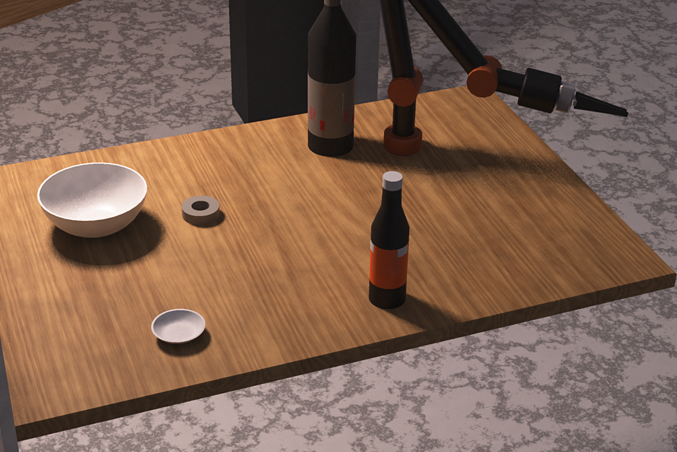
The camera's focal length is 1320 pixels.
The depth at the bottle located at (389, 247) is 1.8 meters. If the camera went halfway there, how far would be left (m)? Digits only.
0.9

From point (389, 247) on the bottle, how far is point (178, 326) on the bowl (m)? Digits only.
0.31

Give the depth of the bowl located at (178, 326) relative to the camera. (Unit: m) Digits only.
1.81

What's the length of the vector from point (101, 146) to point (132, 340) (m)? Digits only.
2.1

